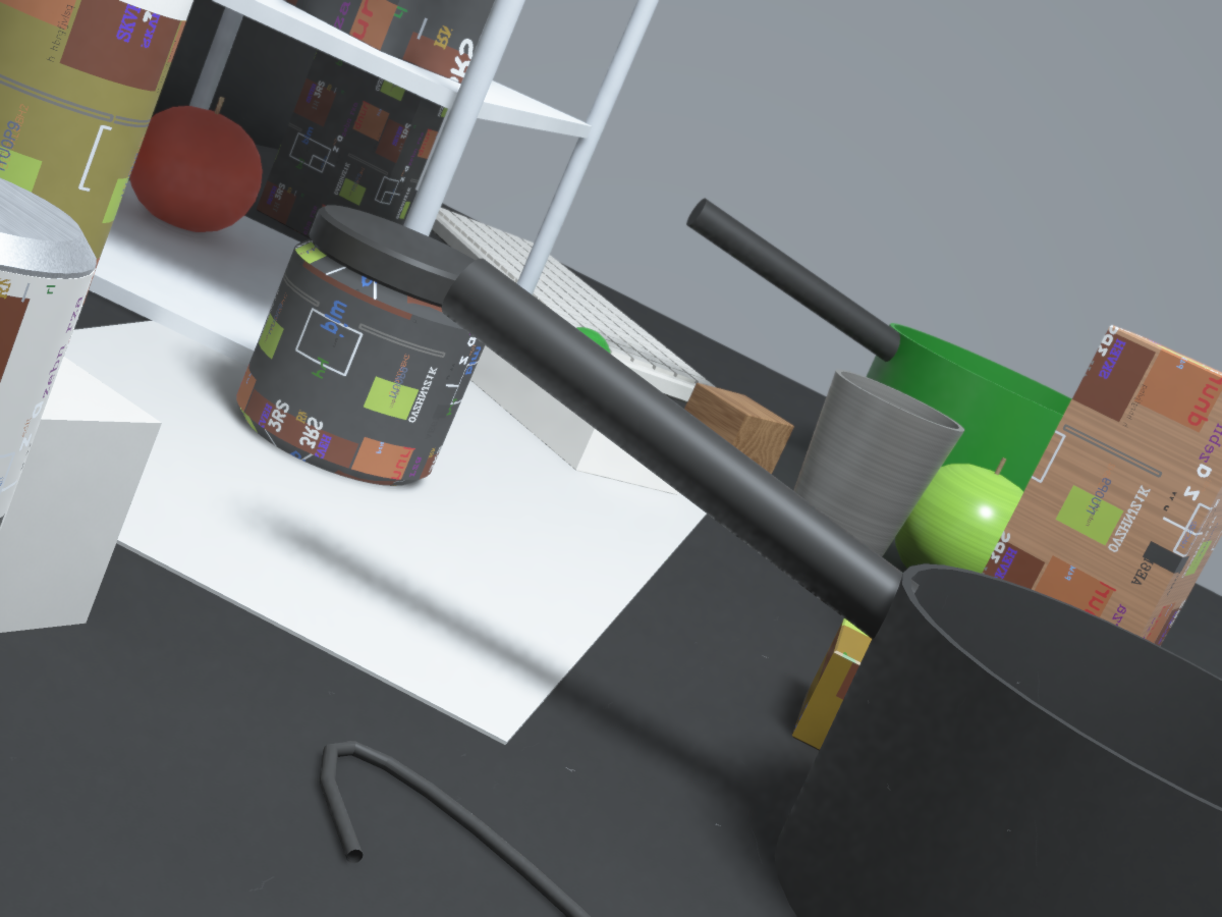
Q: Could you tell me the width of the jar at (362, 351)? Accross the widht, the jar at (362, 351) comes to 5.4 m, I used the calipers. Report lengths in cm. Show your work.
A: 5.4 m can't be right, so I'll go by the picture.
Distance from the camera ≈ 66.8 cm
Edge pixels: (270, 310), (466, 388)
Span in the image = √((466 - 270)² + (388 - 310)²) = 211 px
Focal length ≈ 1600 px
True span = distance from the camera · span in the image / focal length = 66.8 · 211 / 1600 = 8.8 cm
